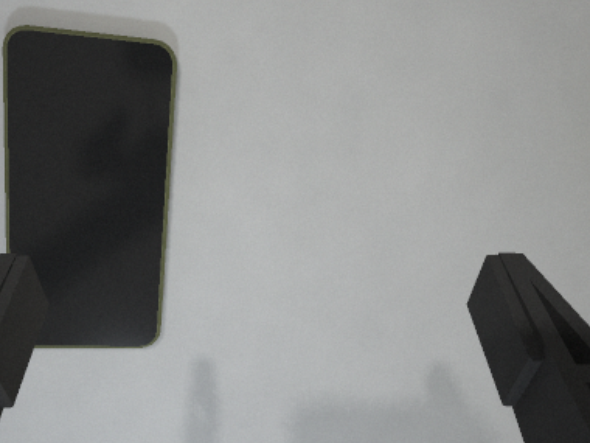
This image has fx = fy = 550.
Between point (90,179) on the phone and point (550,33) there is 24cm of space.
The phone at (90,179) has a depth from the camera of 24cm.
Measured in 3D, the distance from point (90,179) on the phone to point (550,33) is 24cm.
